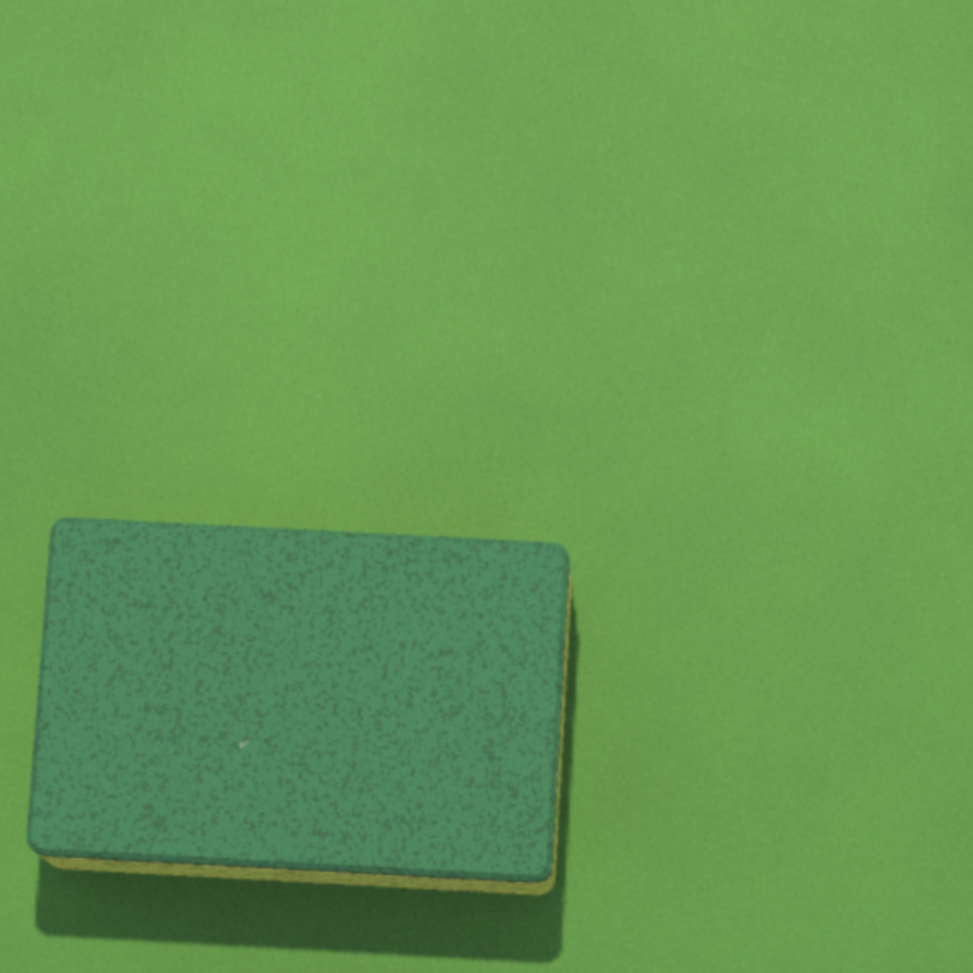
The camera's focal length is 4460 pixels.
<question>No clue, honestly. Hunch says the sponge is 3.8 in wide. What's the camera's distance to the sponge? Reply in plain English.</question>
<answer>Relative to the camera, the sponge sits at a depth of 30.7 in.</answer>
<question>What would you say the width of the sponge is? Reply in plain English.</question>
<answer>The width across the sponge works out to 2.4 in.</answer>
